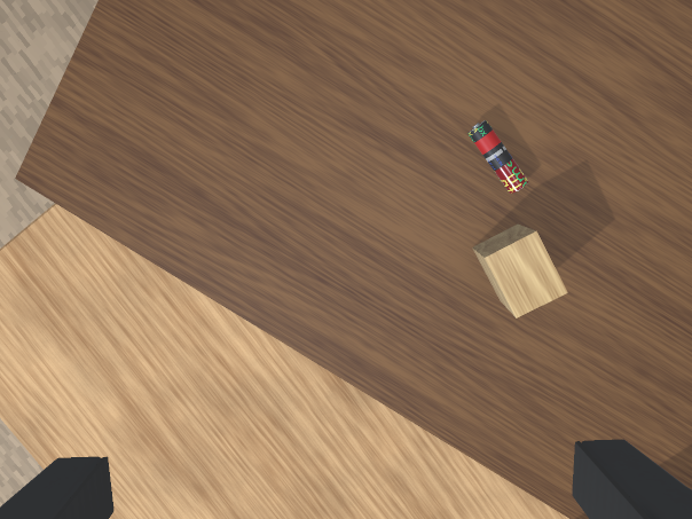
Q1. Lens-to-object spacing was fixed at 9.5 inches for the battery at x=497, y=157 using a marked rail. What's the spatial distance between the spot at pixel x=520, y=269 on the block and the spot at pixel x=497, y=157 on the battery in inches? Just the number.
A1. 2.2

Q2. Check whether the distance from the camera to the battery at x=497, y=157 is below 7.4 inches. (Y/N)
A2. N

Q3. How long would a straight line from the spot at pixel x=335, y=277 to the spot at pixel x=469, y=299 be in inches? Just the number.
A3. 2.8

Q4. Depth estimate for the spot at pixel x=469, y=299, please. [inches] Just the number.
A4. 10.4

